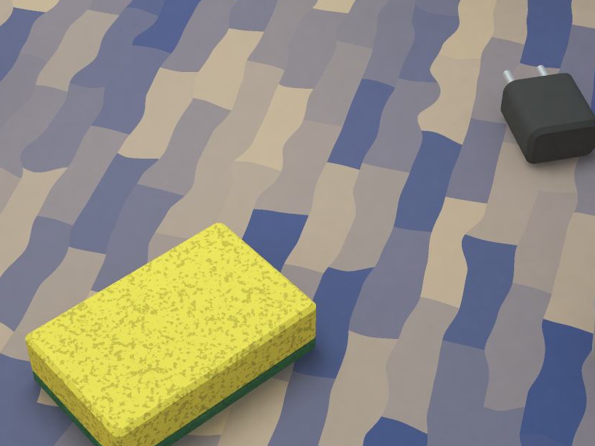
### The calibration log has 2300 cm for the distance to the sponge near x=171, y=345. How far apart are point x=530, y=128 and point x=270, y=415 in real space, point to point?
20.6 cm.

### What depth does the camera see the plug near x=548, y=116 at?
65.8 cm.

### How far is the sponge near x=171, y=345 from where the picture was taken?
I think there's been a mix-up: it looks like 54.9 cm, not 2300 cm.

